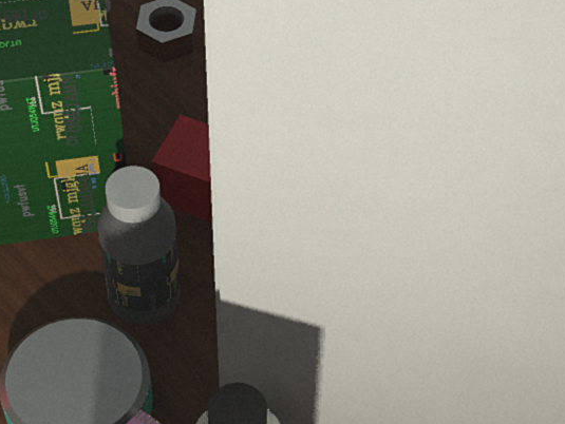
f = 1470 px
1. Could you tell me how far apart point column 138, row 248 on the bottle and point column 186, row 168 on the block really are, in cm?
9.6
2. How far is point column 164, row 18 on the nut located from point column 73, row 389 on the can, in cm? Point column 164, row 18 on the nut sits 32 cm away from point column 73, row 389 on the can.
32
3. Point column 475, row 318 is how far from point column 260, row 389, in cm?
14.4
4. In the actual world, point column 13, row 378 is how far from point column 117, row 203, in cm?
11.9
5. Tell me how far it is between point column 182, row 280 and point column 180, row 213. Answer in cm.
5.2
